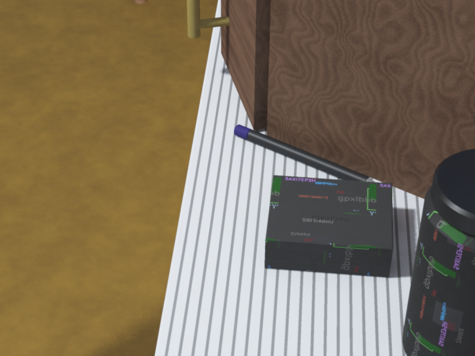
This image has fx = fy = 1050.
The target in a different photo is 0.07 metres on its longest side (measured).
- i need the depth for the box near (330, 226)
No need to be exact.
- Seen from the camera, the box near (330, 226) lies at a depth of 0.74 metres.
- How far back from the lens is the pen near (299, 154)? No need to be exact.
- The camera is separated from the pen near (299, 154) by 0.83 metres.
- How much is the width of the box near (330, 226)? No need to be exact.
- The physical width of the box near (330, 226) comes out to 0.09 metres.
